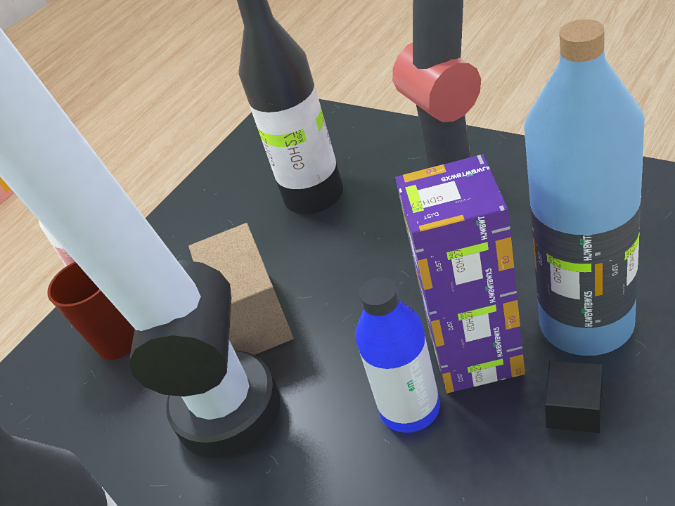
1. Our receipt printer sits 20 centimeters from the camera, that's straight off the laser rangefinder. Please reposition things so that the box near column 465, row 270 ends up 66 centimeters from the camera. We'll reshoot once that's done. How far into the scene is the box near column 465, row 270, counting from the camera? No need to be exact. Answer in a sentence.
The range from the camera to the box near column 465, row 270 is 65 centimeters.
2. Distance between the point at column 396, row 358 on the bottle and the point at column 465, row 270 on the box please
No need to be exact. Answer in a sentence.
The distance from the point at column 396, row 358 on the bottle to the point at column 465, row 270 on the box is 9 centimeters.
